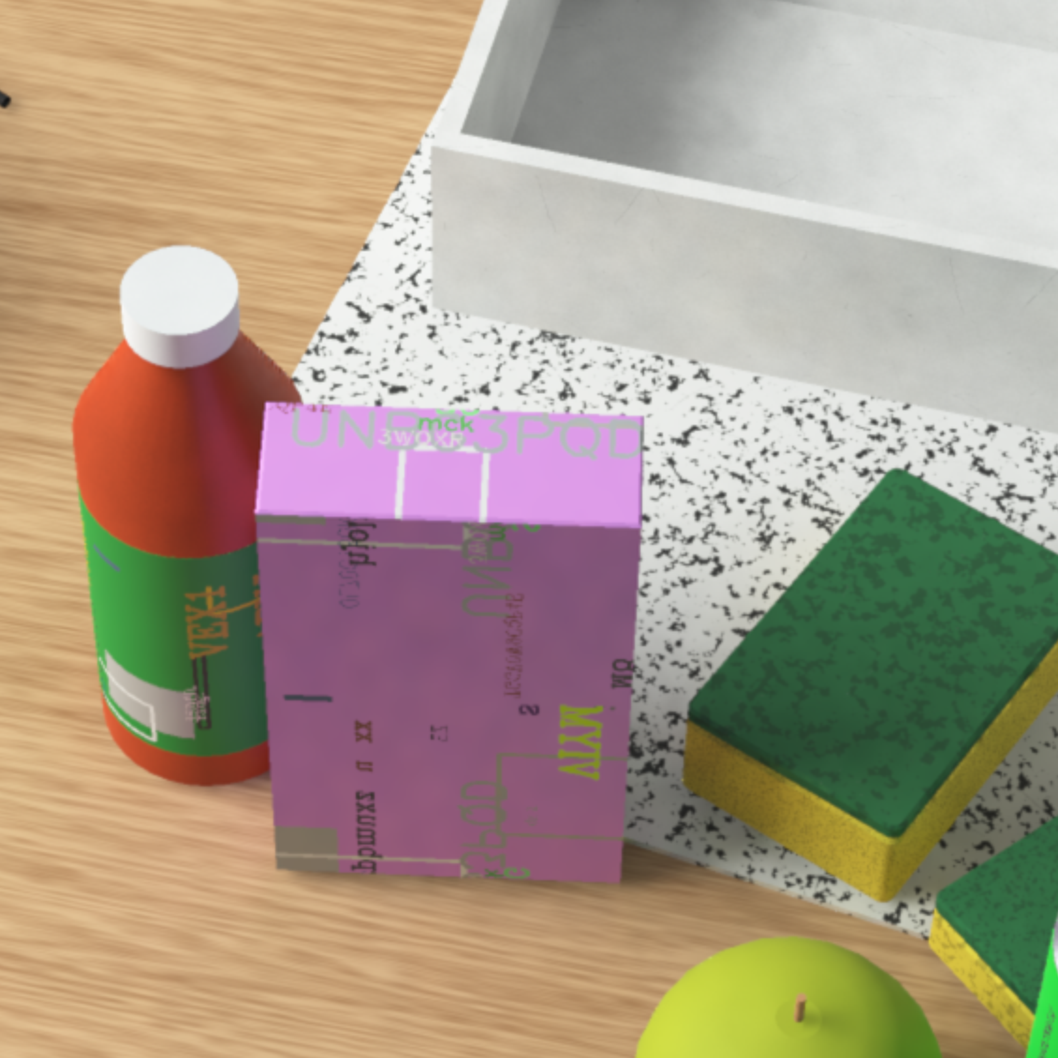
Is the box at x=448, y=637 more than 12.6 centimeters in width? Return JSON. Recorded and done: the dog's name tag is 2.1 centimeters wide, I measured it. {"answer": false}
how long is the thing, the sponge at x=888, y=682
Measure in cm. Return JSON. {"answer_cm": 11.4}
